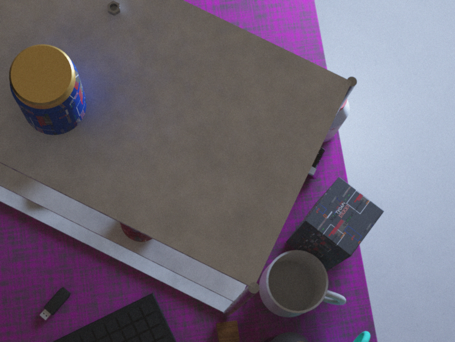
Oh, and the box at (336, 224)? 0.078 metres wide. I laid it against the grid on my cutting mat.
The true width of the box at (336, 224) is 0.078 metres.
